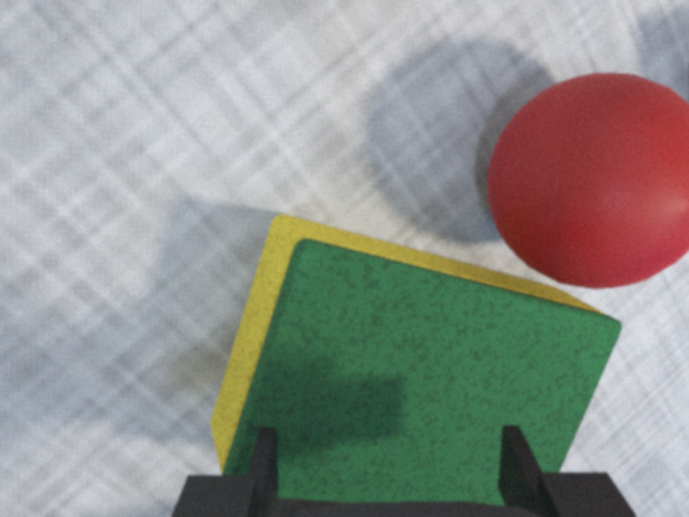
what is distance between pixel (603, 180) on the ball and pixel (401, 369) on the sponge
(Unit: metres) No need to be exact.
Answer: 0.07 m.
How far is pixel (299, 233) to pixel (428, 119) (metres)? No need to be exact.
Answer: 0.06 m.
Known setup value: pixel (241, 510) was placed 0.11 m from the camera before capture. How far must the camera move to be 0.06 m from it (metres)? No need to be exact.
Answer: 0.05 m.
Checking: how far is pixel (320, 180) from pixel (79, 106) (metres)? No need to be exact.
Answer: 0.06 m.
